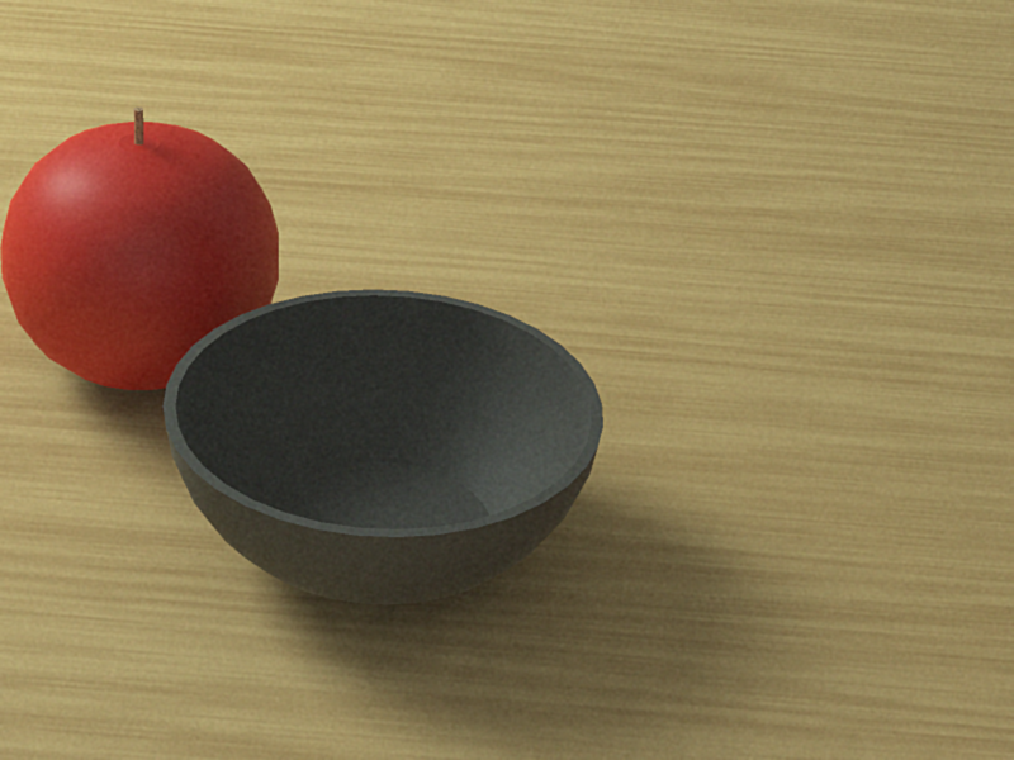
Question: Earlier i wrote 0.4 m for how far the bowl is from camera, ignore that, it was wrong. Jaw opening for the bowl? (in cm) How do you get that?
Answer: Depth: about 66.9 cm
Edges: (170, 446), (597, 446)
Size in pixels = 597 - 170 = 427 px
Focal length: about 2760 px
Physical size = depth * size in pixels / focal length = 66.9 * 427 / 2760 = 10.4 cm
